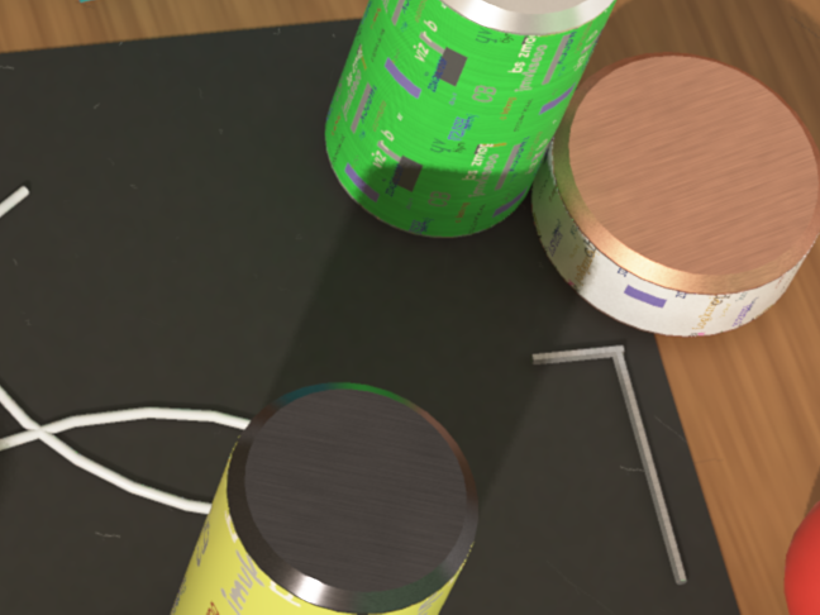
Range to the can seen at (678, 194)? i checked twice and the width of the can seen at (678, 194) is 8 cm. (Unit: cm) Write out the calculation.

Real size = 8.0 cm, as given
Edges: (553, 136), (807, 254)
Size in pixels = √((807 - 553)² + (254 - 136)²) = 280 px
Focal length ≈ 3900 px
Distance from the camera = focal length · real size / size in pixels = 3900 · 8.0 / 280 = 111.4 cm
